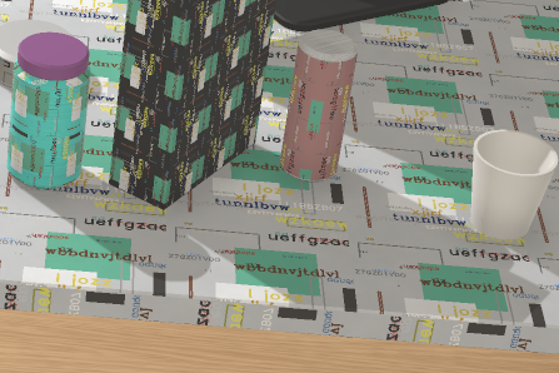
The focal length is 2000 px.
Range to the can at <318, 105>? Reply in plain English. About 1.77 meters from the camera.
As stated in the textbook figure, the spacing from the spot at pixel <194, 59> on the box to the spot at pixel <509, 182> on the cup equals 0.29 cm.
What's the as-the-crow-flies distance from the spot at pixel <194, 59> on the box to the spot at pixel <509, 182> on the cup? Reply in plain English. I think there's been a mix-up: it looks like 0.29 meters, not 0.29 cm.
